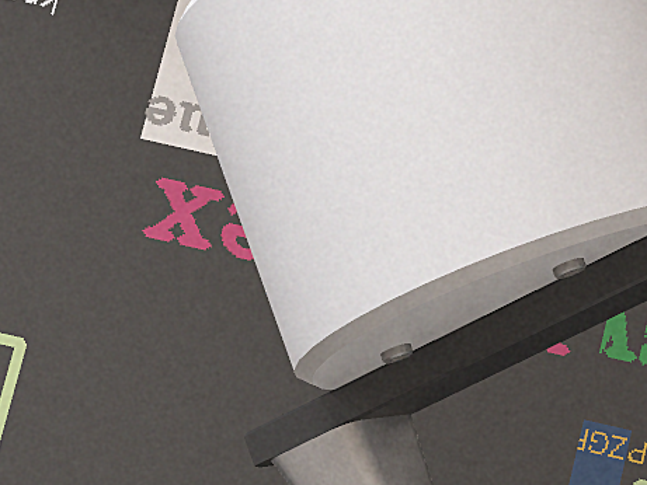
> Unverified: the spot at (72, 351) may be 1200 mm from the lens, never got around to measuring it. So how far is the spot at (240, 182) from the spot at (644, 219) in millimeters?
roughly 65 mm
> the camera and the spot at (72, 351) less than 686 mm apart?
nope
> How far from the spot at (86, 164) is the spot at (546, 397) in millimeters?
roughly 123 mm
